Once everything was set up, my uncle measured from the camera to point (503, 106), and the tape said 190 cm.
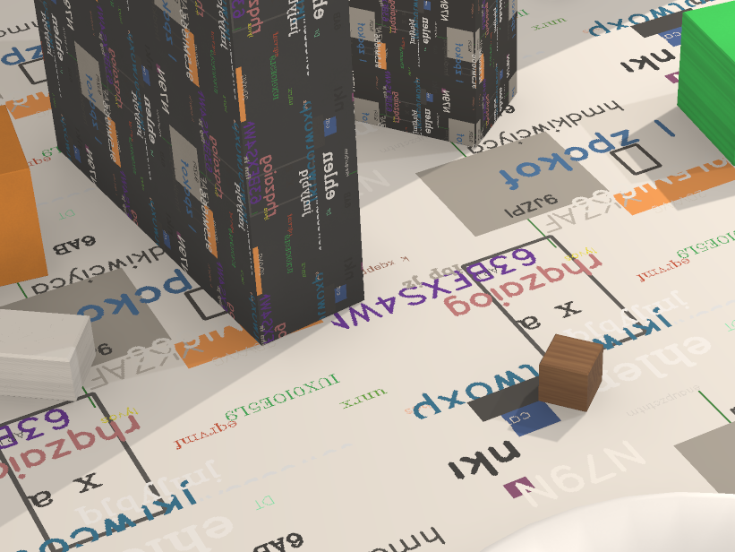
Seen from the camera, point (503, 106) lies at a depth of 190 cm.
